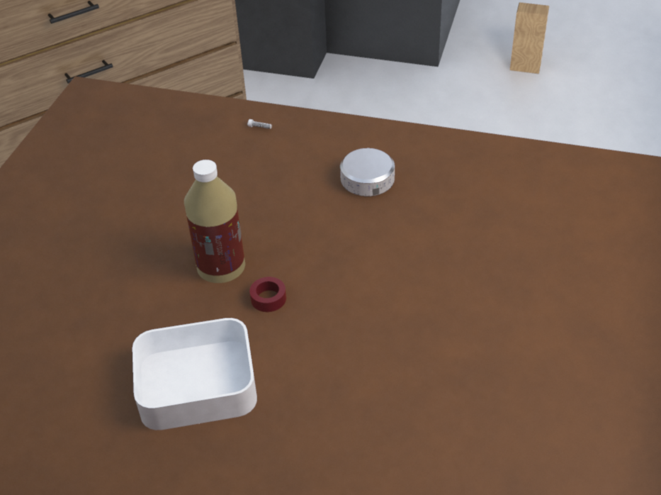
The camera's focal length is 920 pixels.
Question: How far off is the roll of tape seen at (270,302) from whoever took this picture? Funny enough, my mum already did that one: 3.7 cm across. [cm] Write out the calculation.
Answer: True size ≈ 3.7 cm, as given
Edge pixels: (251, 296), (285, 292)
Apparent size = √((285 − 251)² + (296 − 292)²) = 34 px
Depth = focal length × true size ÷ apparent size = 920 × 3.7 ÷ 34 = 100.1 cm
